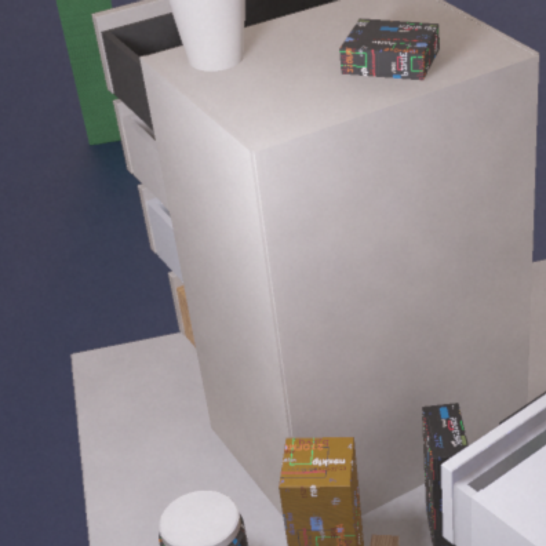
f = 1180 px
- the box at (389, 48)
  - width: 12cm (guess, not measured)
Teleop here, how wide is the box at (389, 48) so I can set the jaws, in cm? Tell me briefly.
Around 9.2cm across.

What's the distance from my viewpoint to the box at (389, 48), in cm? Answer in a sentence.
The box at (389, 48) sits about 112.2cm away.

